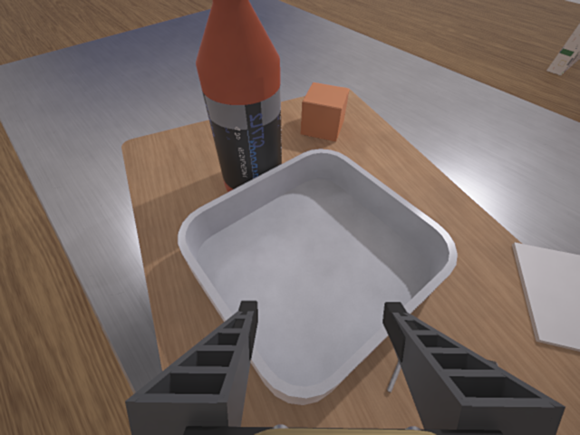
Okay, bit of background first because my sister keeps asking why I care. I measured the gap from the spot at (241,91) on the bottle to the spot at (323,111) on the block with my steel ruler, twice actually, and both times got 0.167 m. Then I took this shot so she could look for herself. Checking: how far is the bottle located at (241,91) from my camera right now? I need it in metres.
The camera is 0.23 m from the bottle located at (241,91).
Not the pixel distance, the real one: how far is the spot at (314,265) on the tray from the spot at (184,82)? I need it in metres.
I get 0.403 m.
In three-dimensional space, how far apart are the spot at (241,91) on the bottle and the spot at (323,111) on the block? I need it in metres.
Using the given value, 0.167 m.
